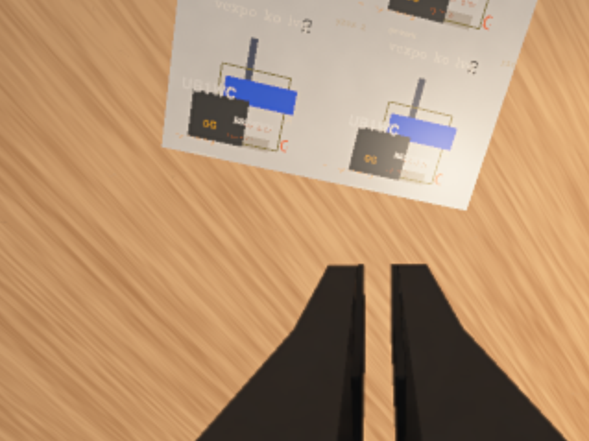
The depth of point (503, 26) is 284 mm.
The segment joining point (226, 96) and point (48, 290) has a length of 199 mm.
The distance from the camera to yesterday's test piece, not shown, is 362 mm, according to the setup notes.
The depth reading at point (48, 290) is 407 mm.
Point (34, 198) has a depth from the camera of 373 mm.
